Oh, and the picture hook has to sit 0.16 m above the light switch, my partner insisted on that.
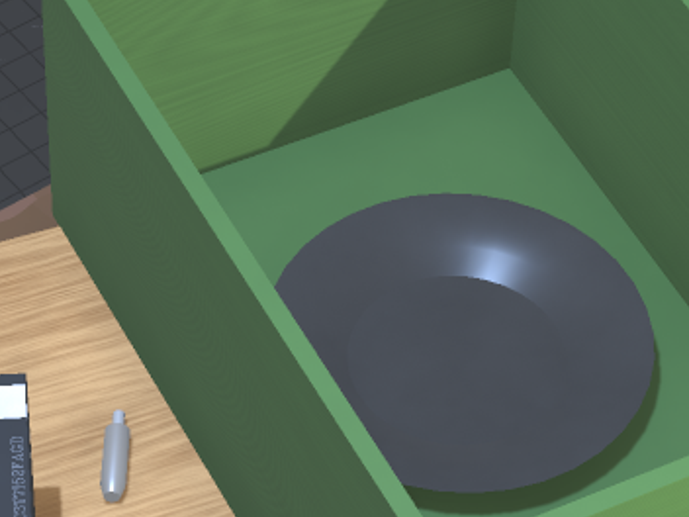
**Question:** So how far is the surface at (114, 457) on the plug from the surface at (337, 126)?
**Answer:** The vector from the surface at (114, 457) on the plug to the surface at (337, 126) has a length of 0.24 m.

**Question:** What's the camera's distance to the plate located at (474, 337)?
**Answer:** Relative to the camera, the plate located at (474, 337) sits at a depth of 1.56 m.

